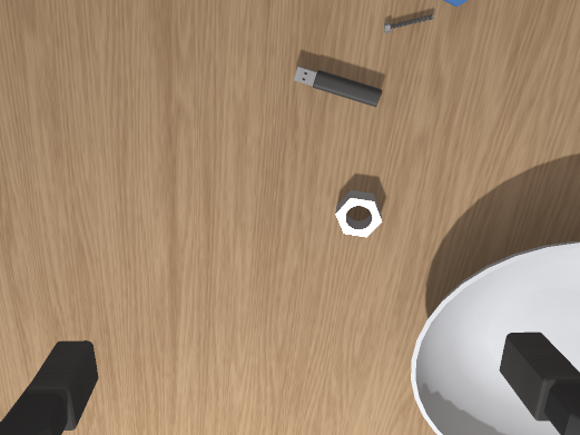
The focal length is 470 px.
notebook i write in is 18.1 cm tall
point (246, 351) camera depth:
38.1 cm
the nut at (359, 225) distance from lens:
31.4 cm
